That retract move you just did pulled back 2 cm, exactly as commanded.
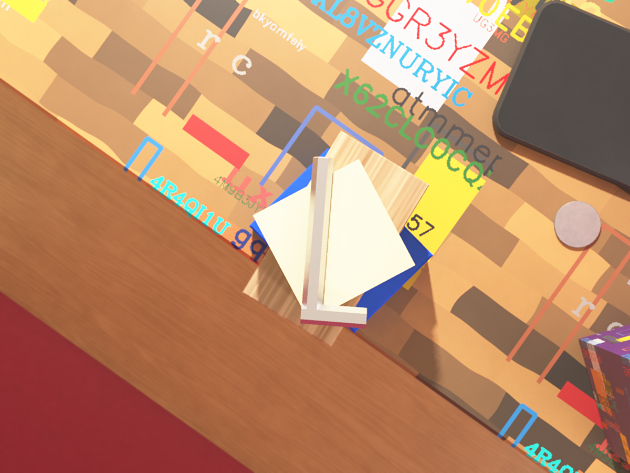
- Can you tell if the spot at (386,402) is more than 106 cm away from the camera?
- yes
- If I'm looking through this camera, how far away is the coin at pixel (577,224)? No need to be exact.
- I'd estimate 56 cm.
